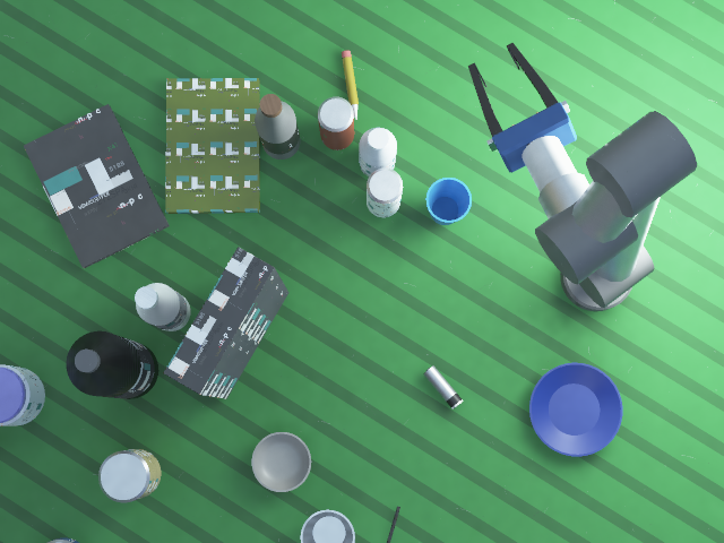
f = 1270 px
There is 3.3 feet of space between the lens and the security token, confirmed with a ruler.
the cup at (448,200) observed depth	6.5 feet
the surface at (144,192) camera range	6.5 feet
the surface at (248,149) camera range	6.5 feet
